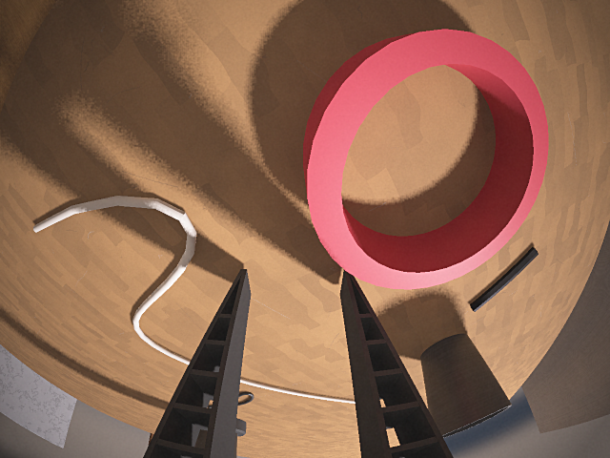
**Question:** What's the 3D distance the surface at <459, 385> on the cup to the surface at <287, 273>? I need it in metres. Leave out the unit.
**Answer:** 0.153

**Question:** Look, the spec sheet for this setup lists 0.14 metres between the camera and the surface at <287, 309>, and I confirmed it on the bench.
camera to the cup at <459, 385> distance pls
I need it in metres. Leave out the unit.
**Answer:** 0.141

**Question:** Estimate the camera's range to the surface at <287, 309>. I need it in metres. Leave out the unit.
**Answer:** 0.14

